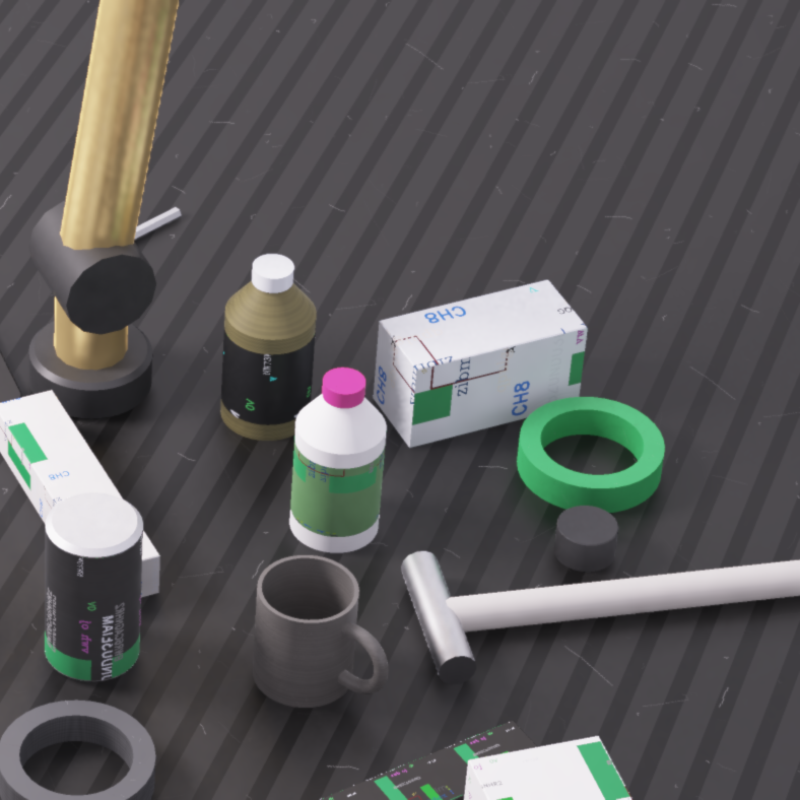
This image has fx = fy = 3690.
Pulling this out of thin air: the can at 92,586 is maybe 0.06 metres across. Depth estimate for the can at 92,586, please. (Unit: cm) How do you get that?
True size ≈ 6.5 cm
Edges: (44, 586), (140, 588)
Size in pixels = √((140 − 44)² + (588 − 586)²) = 96 px
Depth = focal length × true size / size in pixels = 3690 × 6.5 / 96 = 249.8 cm
